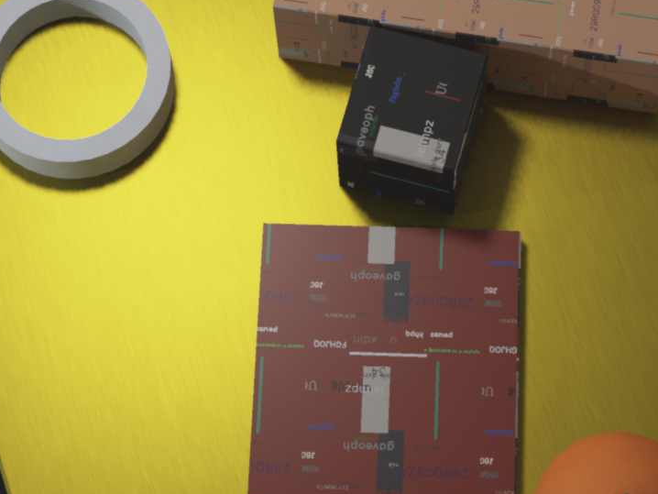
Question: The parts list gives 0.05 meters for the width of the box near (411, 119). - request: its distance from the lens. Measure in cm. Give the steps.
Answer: Actual size = 5.0 cm (from the question)
Edges: (347, 103), (475, 136)
Apparent size = √((475 − 347)² + (136 − 103)²) = 132 px
Focal length ≈ 2550 px
Depth = focal length × actual size / apparent size = 2550 × 5.0 / 132 = 96.6 cm
